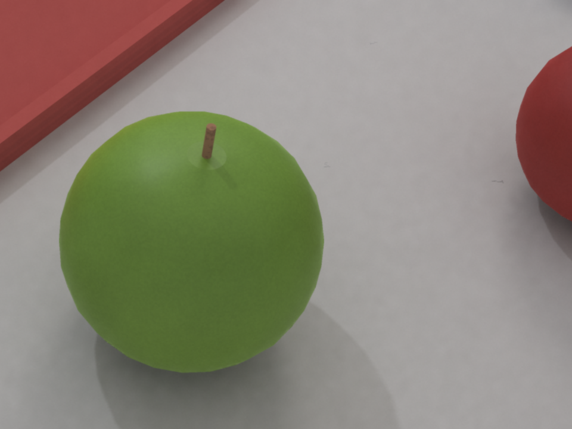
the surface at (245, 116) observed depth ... 48 cm
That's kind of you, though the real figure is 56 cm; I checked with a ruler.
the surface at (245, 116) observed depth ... 56 cm
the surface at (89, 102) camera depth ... 55 cm
